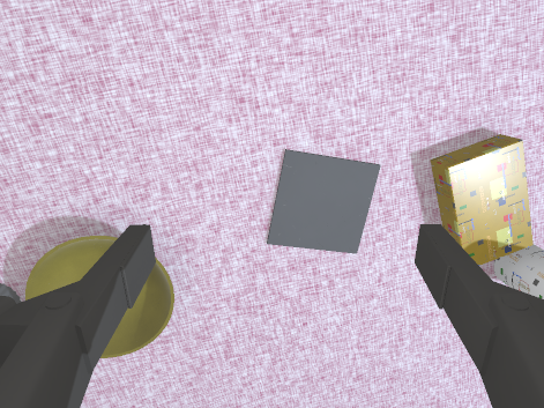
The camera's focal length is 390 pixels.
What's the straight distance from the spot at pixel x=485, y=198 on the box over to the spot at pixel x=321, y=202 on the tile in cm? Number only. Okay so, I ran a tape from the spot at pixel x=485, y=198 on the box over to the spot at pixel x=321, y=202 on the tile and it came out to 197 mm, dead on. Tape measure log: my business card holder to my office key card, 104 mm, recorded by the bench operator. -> 19.7
